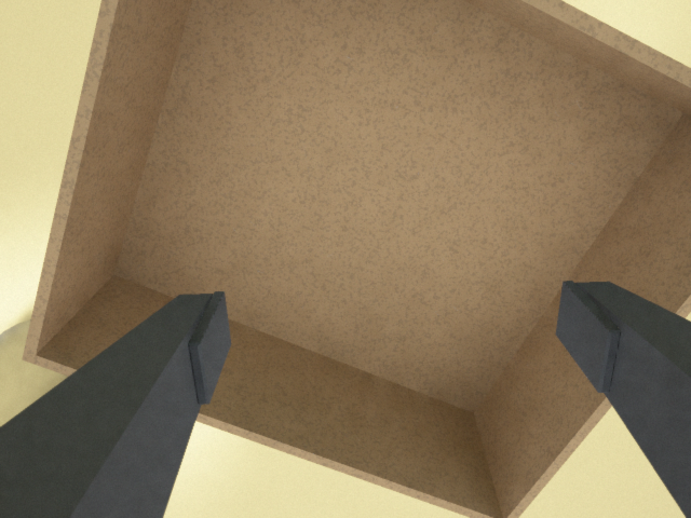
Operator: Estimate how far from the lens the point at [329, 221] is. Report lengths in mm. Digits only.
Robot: 187
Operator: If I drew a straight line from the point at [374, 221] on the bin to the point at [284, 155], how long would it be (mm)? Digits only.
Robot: 38
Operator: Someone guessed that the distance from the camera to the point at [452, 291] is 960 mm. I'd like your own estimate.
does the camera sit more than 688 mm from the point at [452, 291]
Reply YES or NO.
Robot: NO.
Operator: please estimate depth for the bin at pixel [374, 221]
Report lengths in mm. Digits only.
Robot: 186
